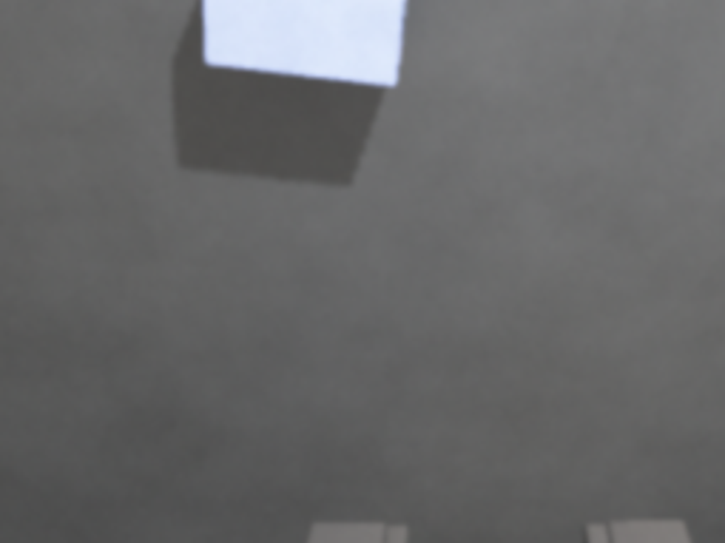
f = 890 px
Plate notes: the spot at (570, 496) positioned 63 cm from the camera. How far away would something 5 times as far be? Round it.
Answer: That would be 315 cm.
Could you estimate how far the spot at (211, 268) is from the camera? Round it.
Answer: The camera is 55 cm from the spot at (211, 268).
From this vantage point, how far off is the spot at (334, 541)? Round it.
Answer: Depth: 12 cm.
